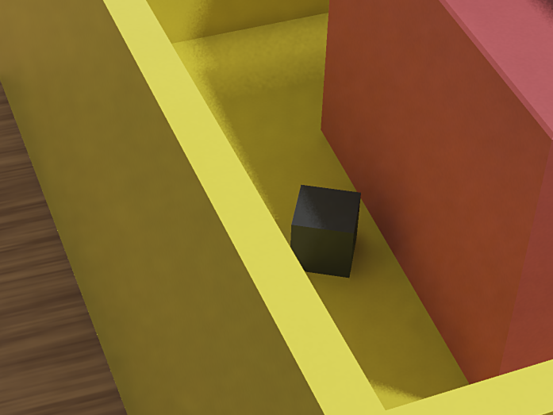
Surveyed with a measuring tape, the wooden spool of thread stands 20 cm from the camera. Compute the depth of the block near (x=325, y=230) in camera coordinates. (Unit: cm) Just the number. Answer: 31.3
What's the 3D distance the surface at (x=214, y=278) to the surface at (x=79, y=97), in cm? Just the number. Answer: 8.8
